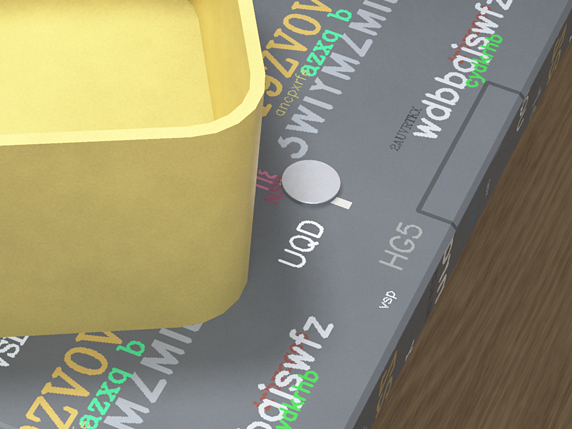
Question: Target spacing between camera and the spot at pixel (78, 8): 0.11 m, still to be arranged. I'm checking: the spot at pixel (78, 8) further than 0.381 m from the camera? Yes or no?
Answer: Yes.

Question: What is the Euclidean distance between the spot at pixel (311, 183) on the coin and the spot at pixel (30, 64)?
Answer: The distance is about 0.107 m.

